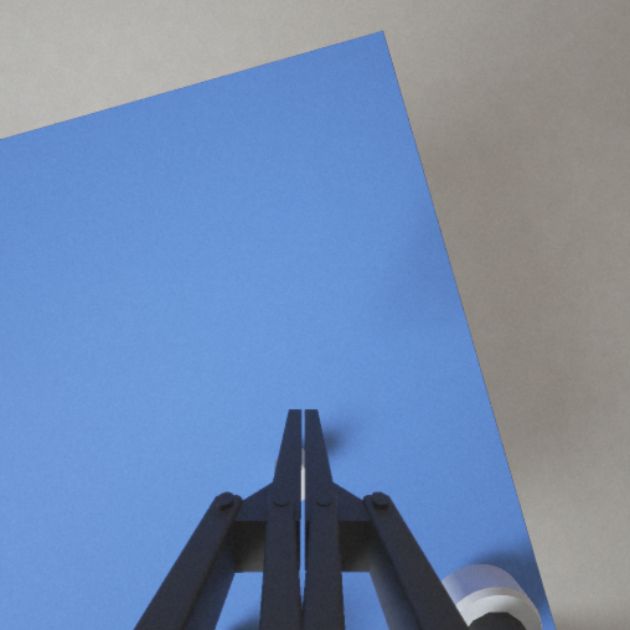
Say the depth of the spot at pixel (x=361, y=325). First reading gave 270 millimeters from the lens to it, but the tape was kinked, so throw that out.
It's roughly 202 millimeters from the lens.
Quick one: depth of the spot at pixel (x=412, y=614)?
49 millimeters, roughly.
